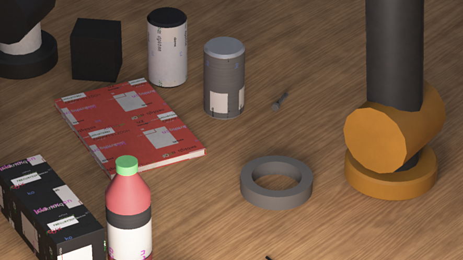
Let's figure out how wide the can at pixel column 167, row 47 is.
0.06m
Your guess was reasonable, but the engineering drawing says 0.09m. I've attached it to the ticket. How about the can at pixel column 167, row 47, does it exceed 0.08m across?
yep
